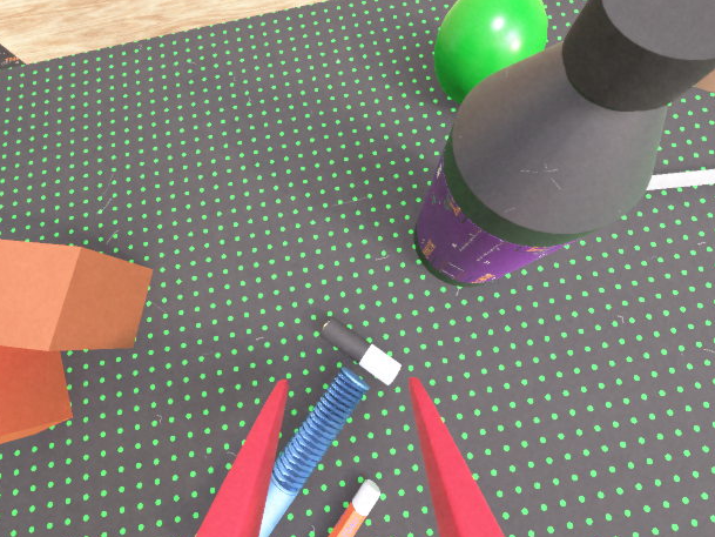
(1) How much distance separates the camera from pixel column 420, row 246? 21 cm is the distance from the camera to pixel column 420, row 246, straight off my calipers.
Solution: 21 cm
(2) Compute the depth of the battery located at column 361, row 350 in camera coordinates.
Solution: 19.9 cm
